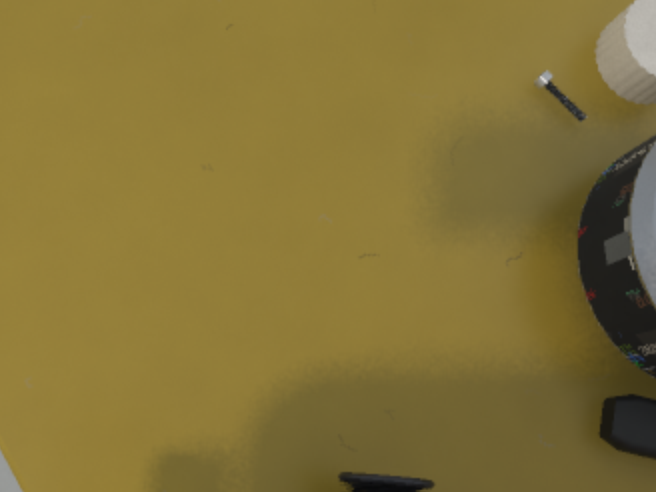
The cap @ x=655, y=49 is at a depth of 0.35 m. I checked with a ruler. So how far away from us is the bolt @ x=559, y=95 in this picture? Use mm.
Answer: 350 mm
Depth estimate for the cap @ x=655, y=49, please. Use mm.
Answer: 350 mm
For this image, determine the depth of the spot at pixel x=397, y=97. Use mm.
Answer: 336 mm
